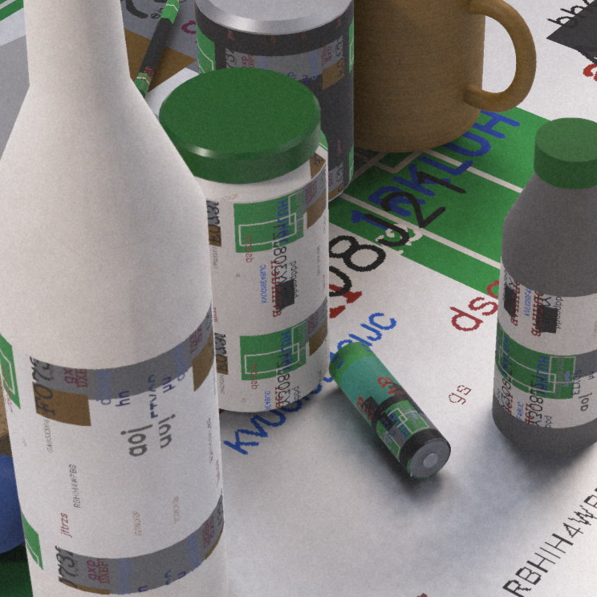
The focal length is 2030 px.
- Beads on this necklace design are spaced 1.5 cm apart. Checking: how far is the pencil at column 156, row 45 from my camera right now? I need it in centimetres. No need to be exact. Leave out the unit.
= 109
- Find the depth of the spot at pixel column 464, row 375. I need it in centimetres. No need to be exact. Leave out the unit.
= 89
